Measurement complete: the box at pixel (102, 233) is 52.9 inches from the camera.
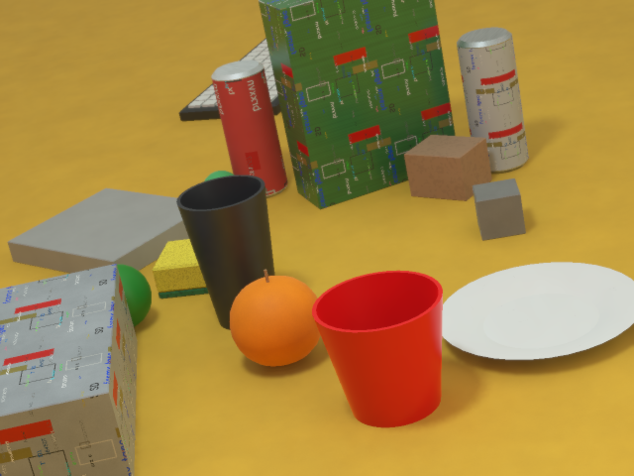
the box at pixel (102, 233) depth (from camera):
52.9 inches.
